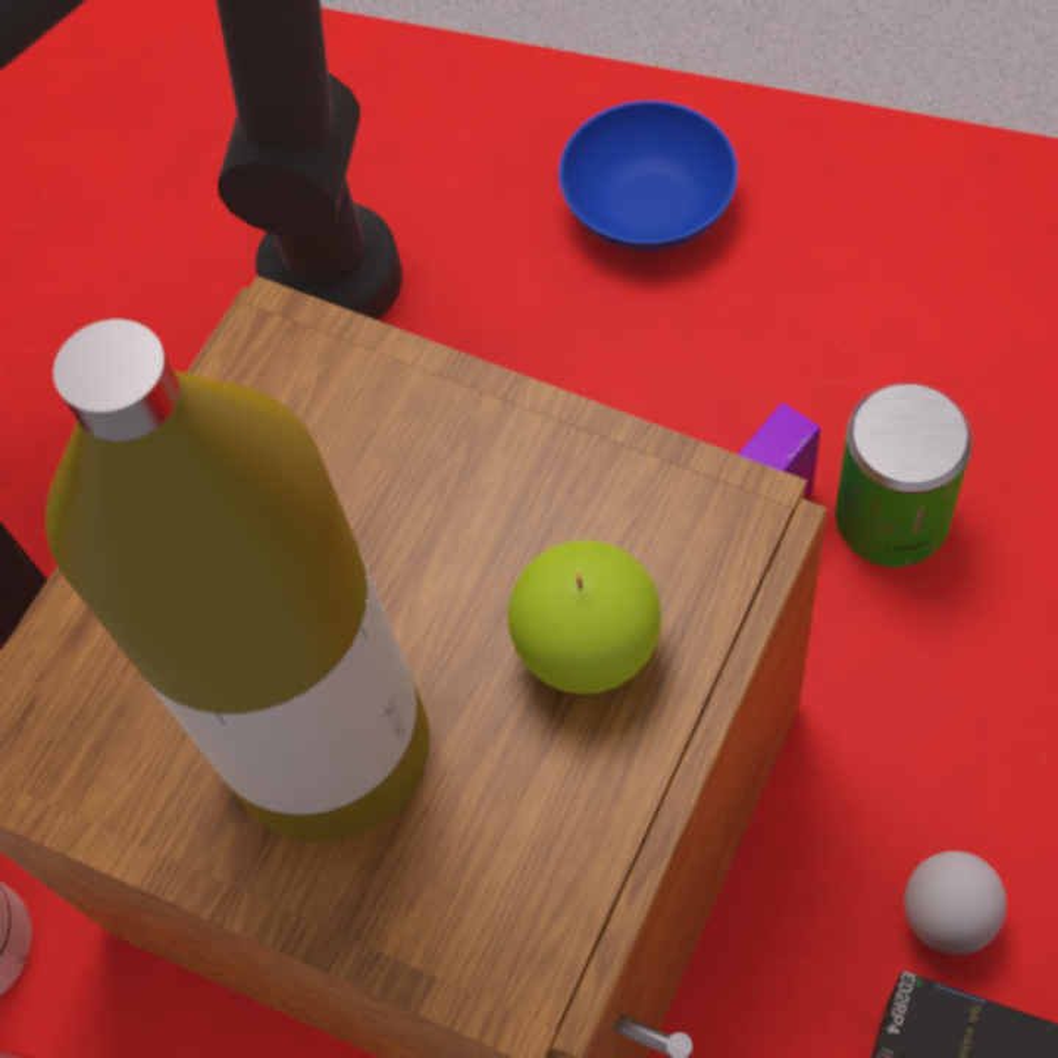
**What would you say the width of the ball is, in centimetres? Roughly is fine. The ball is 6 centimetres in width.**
6

